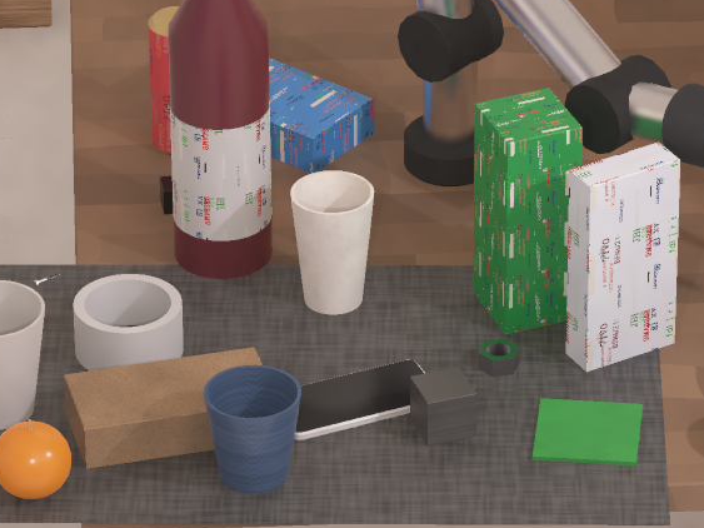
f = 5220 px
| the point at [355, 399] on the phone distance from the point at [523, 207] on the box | 0.22 metres |
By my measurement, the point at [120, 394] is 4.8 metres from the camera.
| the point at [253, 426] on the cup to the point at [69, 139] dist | 2.08 metres |
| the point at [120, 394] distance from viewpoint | 4.8 metres |
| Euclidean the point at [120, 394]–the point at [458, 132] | 0.55 metres |
